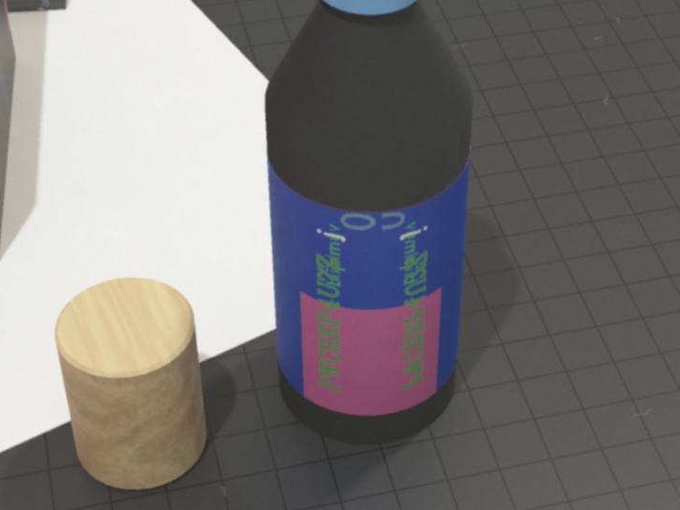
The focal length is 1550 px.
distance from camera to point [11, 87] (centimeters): 64.3
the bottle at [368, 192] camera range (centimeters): 43.4
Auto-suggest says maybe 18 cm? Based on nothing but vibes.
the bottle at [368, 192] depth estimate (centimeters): 43.4
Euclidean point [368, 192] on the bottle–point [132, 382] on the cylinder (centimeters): 9.3
